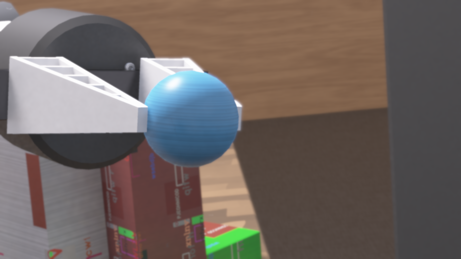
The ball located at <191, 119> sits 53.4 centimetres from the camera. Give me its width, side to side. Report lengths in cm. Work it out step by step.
Depth = 53.4 cm (your figure)
Endpoints: (147, 117), (238, 120)
Apparent size = √((238 − 147)² + (120 − 117)²) = 91 px
Focal length ≈ 1430 px
Physical size = depth × apparent size ÷ focal length = 53.4 × 91 ÷ 1430 = 3.4 cm
